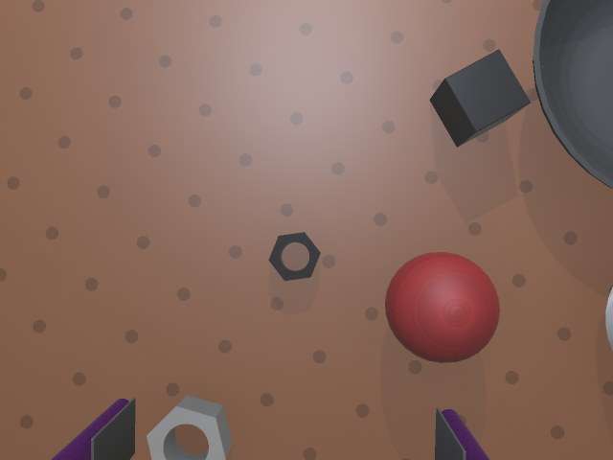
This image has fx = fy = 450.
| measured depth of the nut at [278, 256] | 25.4 centimeters. |
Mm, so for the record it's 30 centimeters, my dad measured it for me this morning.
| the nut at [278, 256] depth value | 30 centimeters. |
